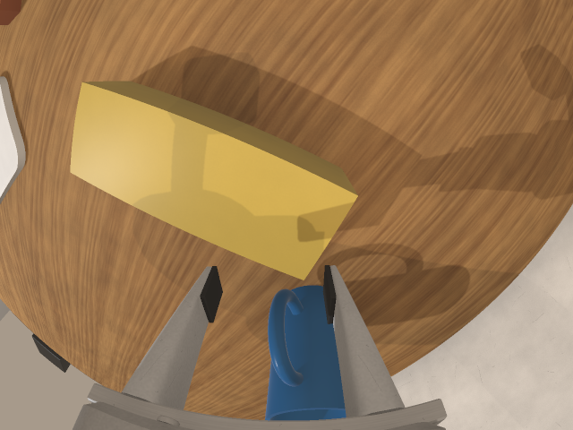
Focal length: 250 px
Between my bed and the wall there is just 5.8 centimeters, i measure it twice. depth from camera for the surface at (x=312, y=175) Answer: 11.5 centimeters.
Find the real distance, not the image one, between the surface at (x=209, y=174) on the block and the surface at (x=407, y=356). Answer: 31.9 centimeters.
